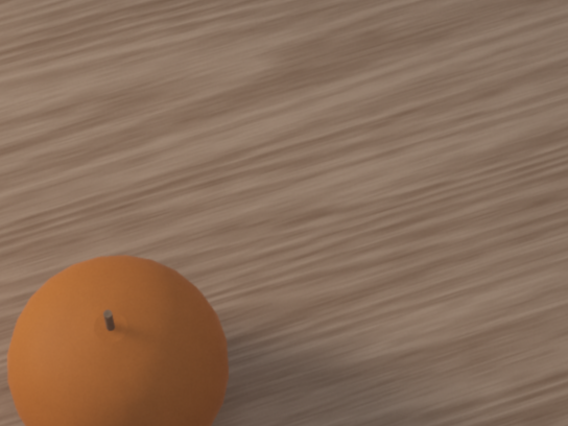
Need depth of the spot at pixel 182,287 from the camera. 51.4 centimetres
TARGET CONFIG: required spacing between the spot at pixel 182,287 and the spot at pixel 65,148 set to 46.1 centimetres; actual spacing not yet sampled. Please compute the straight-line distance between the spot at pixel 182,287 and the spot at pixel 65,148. 10.2 centimetres
